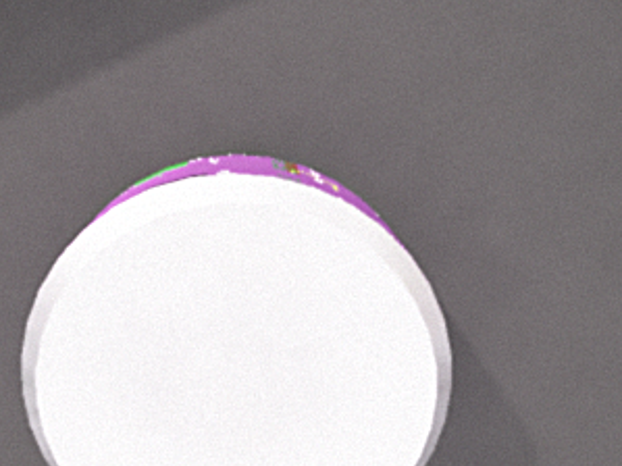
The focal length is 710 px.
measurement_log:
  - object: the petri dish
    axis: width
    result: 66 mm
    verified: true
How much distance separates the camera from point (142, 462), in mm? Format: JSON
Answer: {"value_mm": 136}
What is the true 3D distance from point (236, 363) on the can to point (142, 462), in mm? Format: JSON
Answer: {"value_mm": 29}
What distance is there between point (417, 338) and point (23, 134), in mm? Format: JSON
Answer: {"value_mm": 94}
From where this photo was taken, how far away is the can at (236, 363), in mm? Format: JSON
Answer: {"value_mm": 133}
